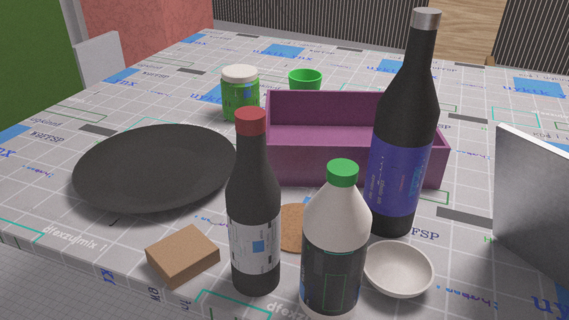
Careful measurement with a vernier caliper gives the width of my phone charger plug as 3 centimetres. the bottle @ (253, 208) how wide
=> 5.7 centimetres
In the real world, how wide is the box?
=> 7.4 centimetres
